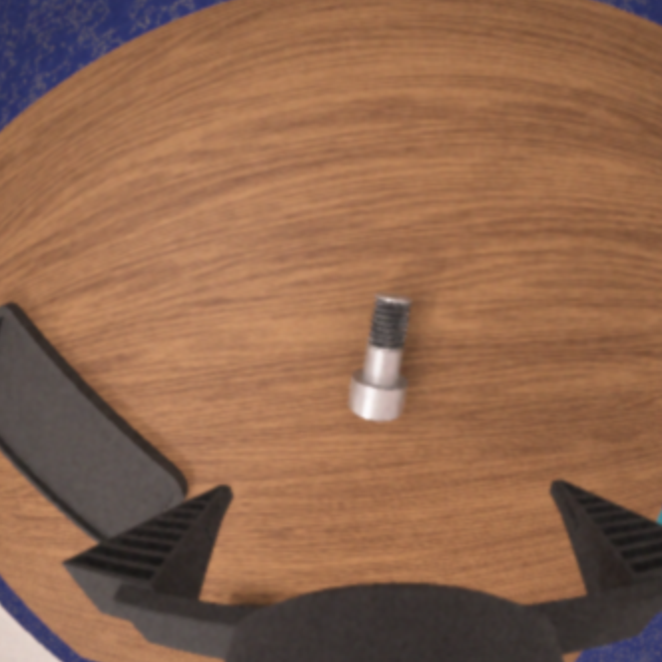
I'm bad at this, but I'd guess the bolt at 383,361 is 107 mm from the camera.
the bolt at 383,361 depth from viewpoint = 184 mm
